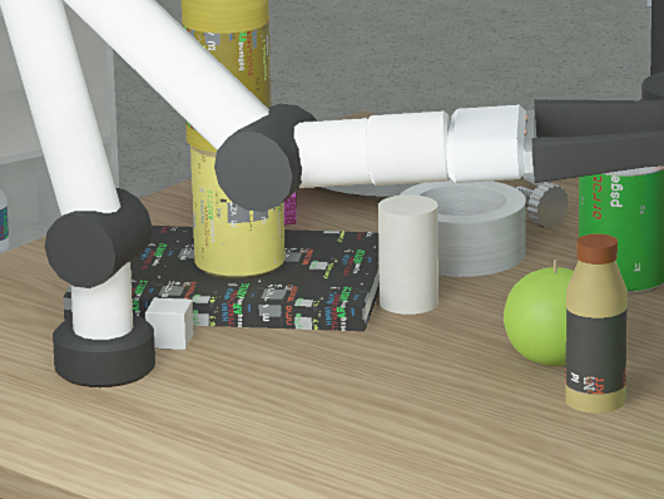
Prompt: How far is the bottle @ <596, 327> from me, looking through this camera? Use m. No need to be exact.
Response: 2.4 m

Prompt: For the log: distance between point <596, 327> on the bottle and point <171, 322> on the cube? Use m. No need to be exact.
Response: 0.4 m

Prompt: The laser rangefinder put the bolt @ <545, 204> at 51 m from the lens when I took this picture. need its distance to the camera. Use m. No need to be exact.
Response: I think there's been a mix-up: it looks like 2.8 m, not 51 m.

